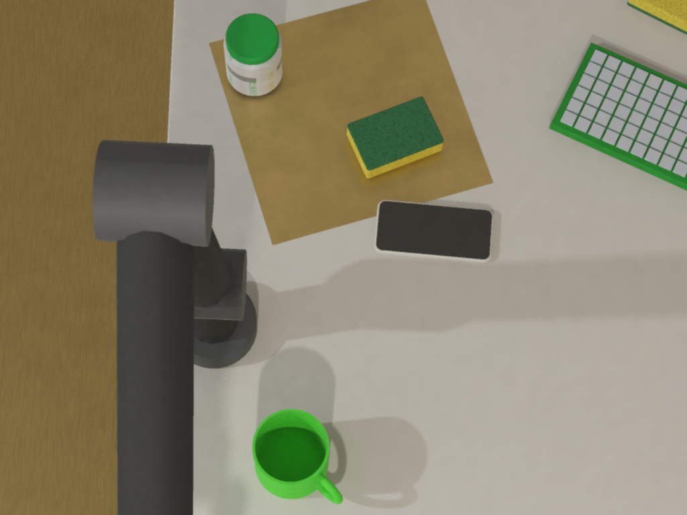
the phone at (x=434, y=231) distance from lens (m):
1.9
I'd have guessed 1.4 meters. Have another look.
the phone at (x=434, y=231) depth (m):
1.9
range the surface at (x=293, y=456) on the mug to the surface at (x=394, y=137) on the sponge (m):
0.4
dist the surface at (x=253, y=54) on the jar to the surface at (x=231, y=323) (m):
0.3
